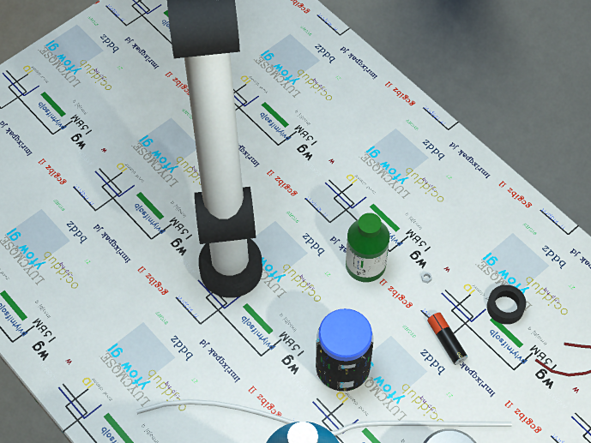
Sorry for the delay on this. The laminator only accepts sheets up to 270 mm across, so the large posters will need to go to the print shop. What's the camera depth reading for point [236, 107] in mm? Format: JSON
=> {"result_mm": 1770}
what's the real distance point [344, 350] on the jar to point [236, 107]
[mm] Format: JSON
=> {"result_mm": 474}
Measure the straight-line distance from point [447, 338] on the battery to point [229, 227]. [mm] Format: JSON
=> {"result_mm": 327}
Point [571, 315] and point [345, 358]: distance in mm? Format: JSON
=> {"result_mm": 342}
